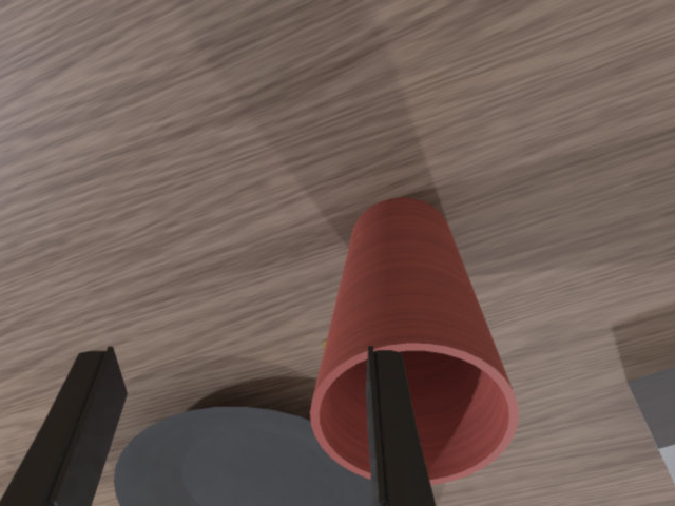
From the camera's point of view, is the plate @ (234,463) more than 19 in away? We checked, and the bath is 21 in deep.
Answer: no
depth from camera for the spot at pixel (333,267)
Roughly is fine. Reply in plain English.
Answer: Relative to the camera, the spot at pixel (333,267) sits at a depth of 12 in.
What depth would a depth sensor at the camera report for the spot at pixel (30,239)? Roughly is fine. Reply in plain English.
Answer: The spot at pixel (30,239) has a depth from the camera of 12 in.
